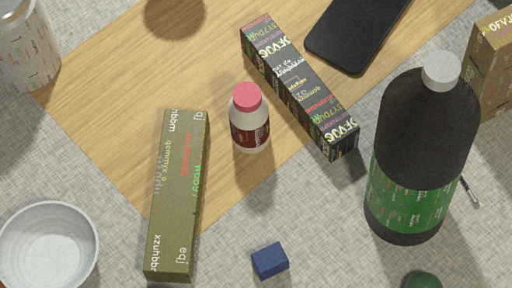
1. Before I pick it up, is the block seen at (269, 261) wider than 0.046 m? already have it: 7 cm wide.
yes
